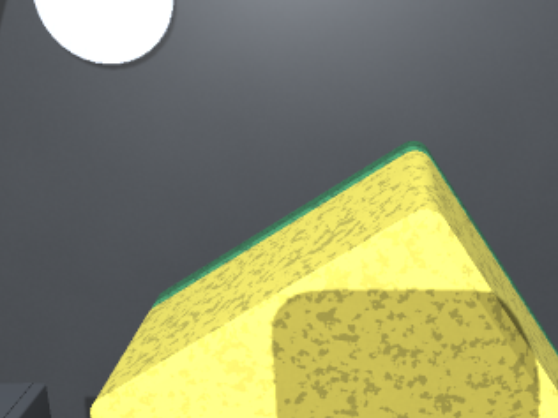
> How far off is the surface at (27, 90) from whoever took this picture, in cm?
Seen from the camera, the surface at (27, 90) lies at a depth of 14.5 cm.
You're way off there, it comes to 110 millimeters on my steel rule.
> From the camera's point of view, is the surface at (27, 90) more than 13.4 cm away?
No
